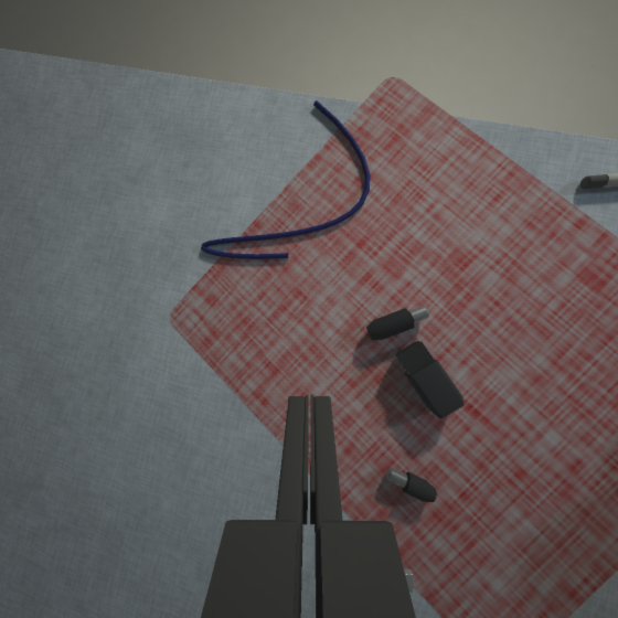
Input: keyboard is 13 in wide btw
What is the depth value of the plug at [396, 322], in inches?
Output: I'd estimate 8 in.
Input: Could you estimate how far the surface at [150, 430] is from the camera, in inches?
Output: Approximately 9 in.
